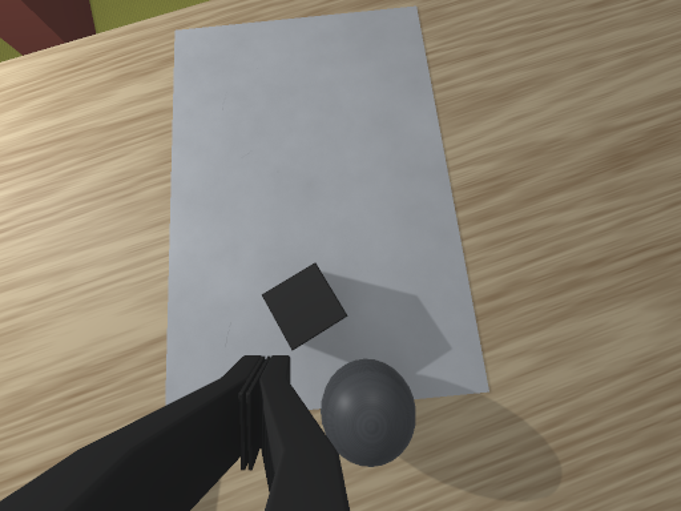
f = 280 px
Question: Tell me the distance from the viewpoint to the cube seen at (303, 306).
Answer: 20.6 cm

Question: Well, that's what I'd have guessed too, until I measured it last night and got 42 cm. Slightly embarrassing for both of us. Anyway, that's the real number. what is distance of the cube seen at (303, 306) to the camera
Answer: 42 cm

